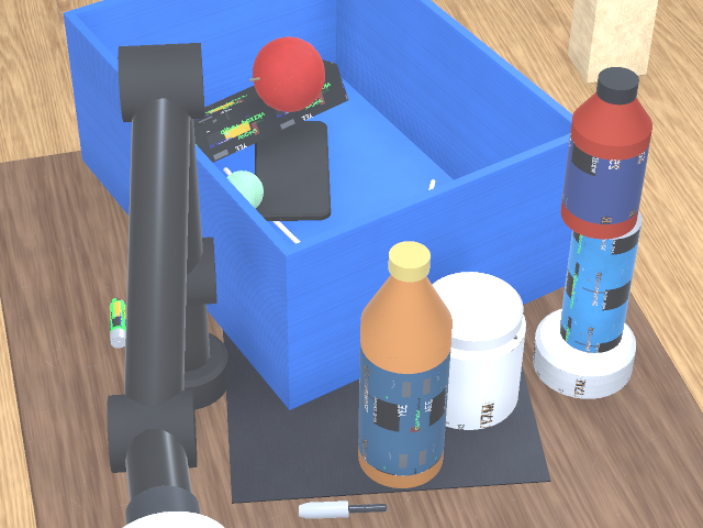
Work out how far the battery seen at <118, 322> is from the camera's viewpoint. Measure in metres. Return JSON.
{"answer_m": 1.38}
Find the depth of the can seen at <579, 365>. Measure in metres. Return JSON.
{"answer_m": 1.317}
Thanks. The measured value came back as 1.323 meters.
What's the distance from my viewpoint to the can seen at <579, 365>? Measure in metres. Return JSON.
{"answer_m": 1.323}
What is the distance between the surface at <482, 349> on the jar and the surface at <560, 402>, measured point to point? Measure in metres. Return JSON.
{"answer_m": 0.126}
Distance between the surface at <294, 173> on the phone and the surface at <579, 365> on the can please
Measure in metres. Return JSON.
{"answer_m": 0.371}
